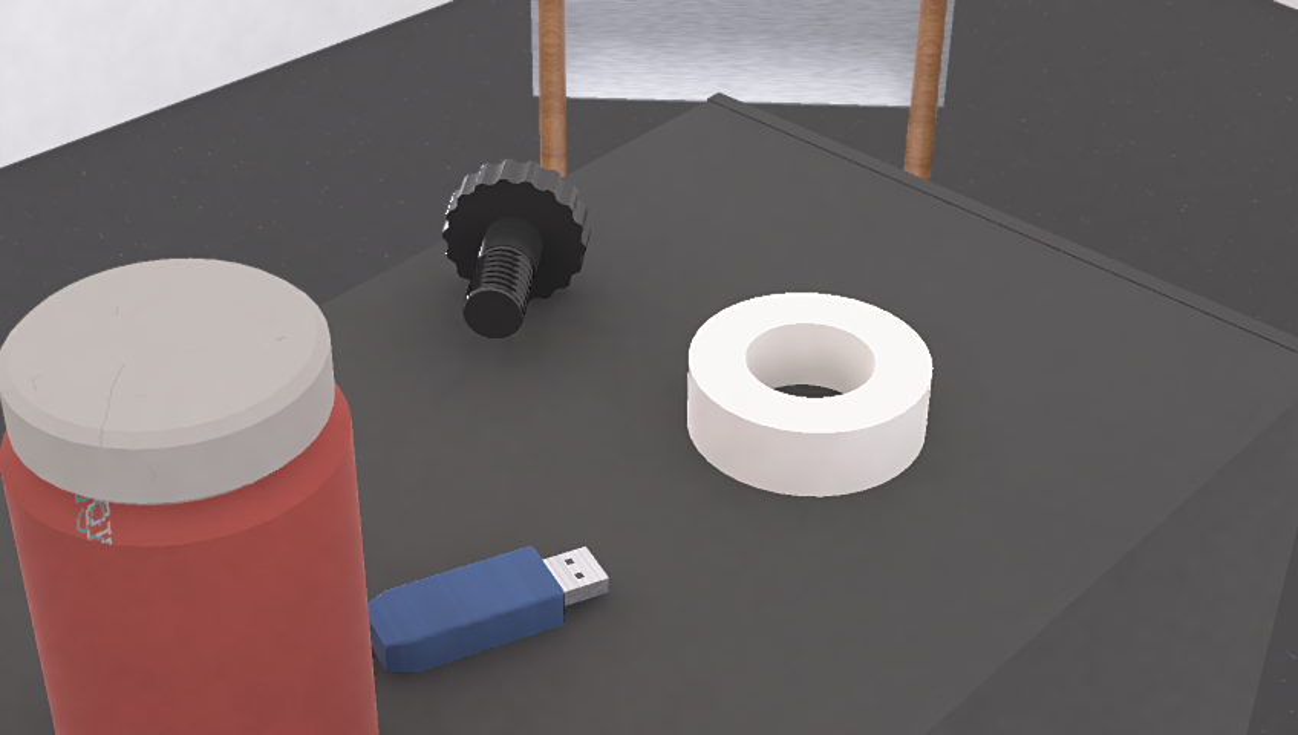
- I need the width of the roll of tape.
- 58 mm.
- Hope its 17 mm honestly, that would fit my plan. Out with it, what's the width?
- 58 mm.
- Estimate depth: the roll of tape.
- 491 mm.
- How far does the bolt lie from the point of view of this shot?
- 543 mm.
